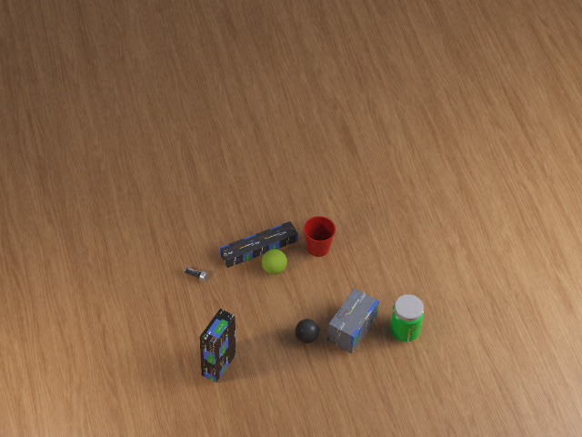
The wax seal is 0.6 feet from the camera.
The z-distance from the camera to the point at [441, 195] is 11.4 feet.
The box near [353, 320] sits 10.4 feet from the camera.
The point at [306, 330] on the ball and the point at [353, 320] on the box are 0.4 feet apart.
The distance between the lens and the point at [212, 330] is 9.9 feet.
